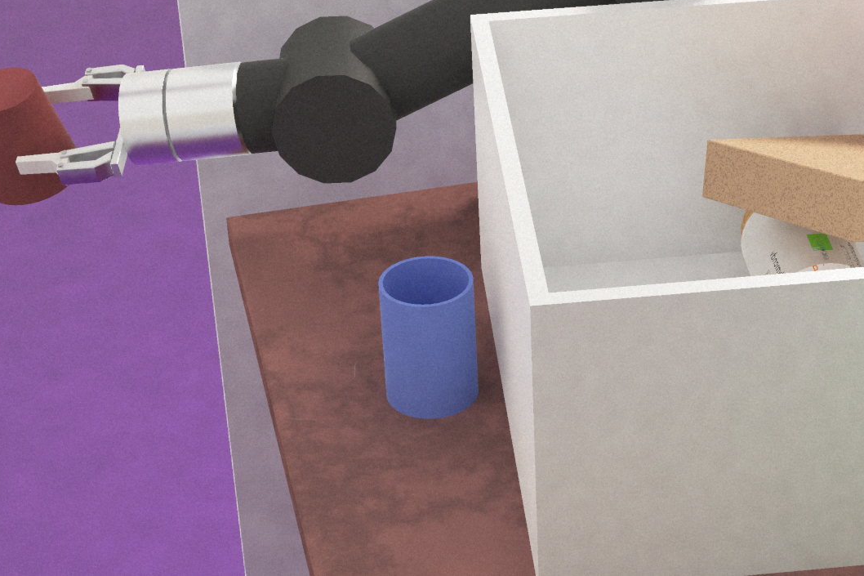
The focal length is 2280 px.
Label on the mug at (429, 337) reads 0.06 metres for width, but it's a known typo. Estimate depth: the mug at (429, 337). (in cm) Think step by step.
Physical size ≈ 6.6 cm
Endpoints: (382, 339), (475, 335)
Size in pixels = √((475 - 382)² + (339 - 335)²) = 93 px
Depth = focal length × physical size / size in pixels = 2280 × 6.6 / 93 = 161.8 cm
